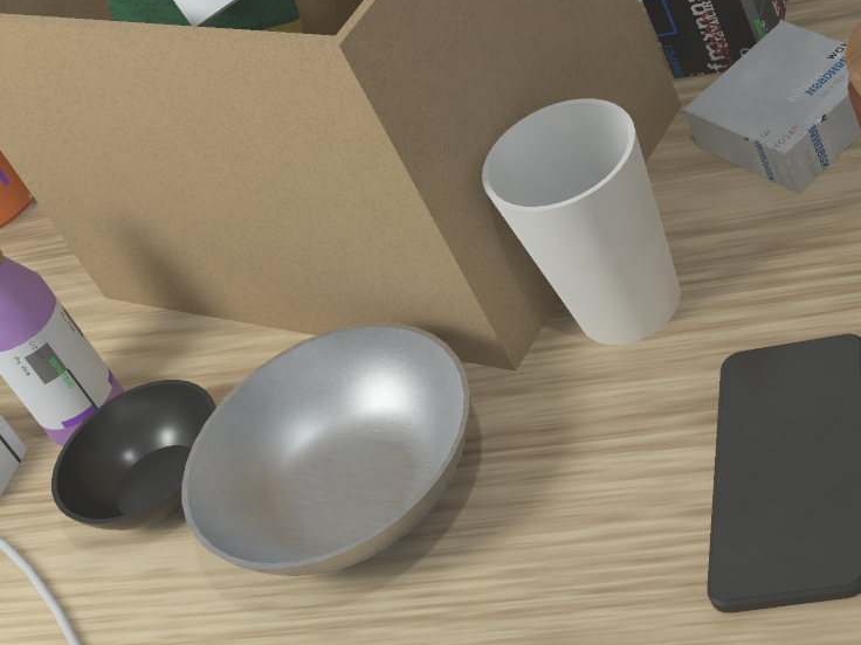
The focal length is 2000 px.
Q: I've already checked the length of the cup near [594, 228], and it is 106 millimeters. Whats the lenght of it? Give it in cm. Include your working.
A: Physical size ≈ 10.6 cm (given)
No estimate is needed, so the answer is 10.6 cm.
